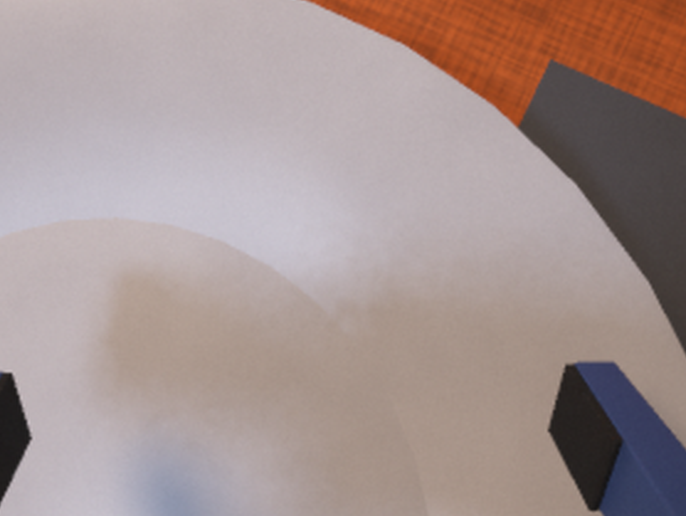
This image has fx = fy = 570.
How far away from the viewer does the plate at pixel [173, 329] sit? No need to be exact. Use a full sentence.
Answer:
The camera is separated from the plate at pixel [173, 329] by 13 centimetres.
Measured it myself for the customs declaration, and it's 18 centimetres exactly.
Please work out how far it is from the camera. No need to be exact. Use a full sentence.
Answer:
The scene depth at the plate at pixel [173, 329] is 18 centimetres.
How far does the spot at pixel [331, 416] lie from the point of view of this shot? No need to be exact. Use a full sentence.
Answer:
The spot at pixel [331, 416] sits 18 centimetres from the camera.
